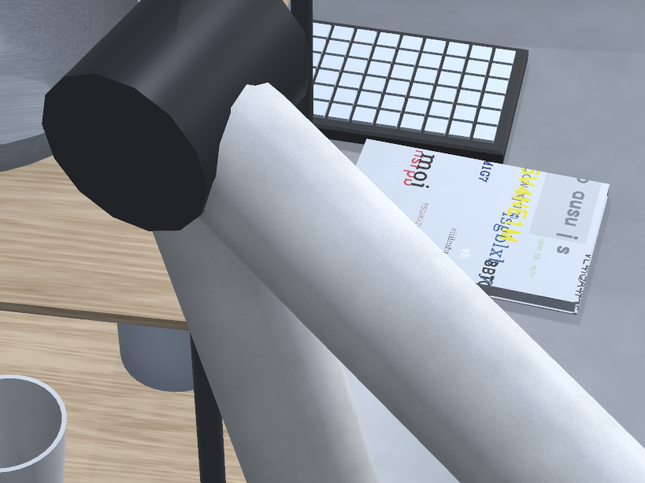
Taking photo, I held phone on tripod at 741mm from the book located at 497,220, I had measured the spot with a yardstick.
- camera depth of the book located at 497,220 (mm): 741
